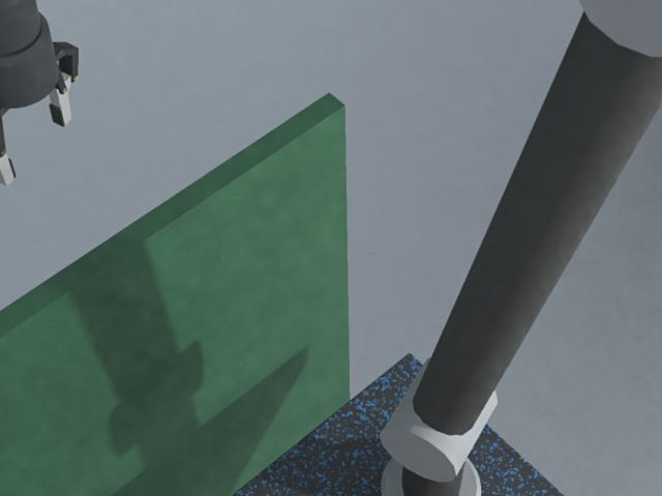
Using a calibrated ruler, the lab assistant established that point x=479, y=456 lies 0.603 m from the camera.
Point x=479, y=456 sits 0.603 m from the camera.
